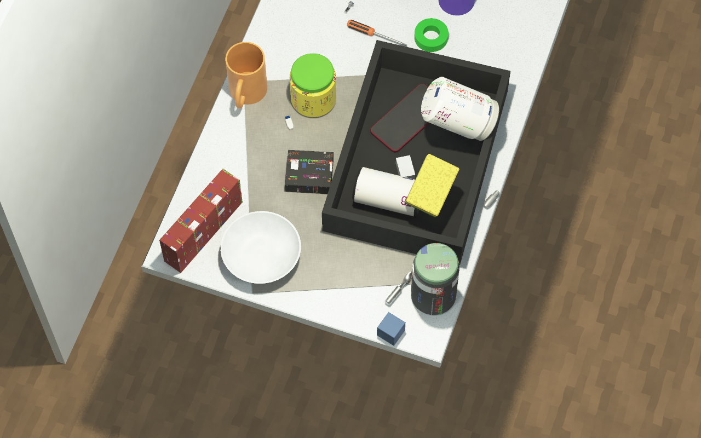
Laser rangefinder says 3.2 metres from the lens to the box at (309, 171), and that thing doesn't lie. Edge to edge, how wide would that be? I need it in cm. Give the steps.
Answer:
Depth ≈ 320.0 cm (from the question)
Edges: (286, 170), (332, 173)
Size in pixels = sqrt((332 - 286)^2 + (173 - 170)^2) = 46 px
Focal length ≈ 1740 px
Actual size = depth * size in pixels / focal length = 320.0 * 46 / 1740 = 8.5 cm
